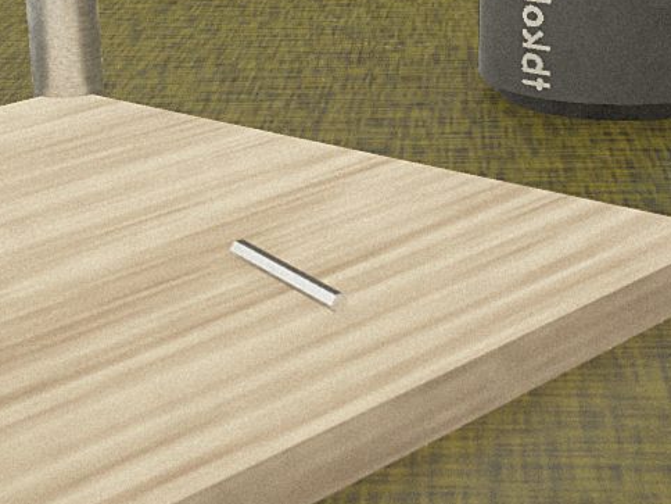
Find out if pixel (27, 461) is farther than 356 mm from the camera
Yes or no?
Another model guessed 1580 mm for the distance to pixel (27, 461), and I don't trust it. No
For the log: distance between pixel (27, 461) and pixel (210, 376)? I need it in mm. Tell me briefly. approx 40 mm
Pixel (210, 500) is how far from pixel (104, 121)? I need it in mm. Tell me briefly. Roughly 217 mm.
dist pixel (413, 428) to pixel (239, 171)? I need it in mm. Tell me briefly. 134 mm or so.
